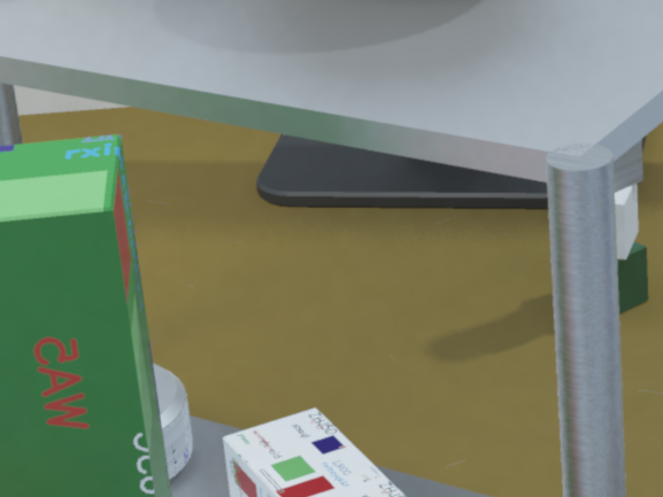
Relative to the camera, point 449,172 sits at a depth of 134.4 cm.
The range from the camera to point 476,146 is 63.5 cm.
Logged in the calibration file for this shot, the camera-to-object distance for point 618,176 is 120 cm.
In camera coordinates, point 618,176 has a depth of 120 cm.
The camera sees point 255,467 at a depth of 102.1 cm.
